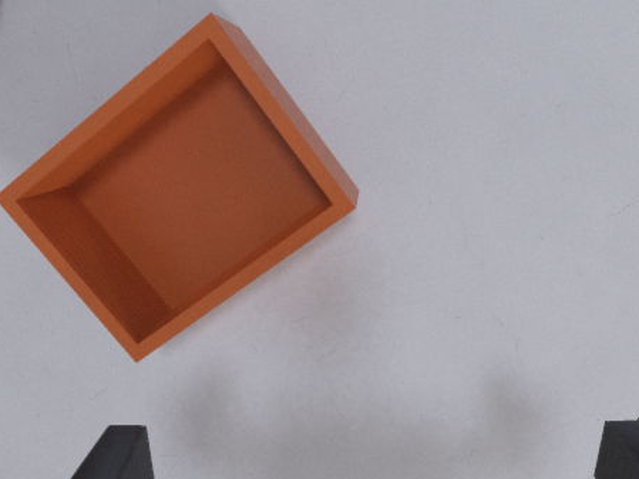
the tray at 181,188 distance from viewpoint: 21.7 centimeters
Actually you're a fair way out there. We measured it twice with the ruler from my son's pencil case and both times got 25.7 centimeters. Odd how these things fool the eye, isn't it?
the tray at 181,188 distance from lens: 25.7 centimeters
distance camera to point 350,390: 27.9 centimeters
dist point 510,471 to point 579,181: 15.7 centimeters
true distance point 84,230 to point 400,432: 18.9 centimeters
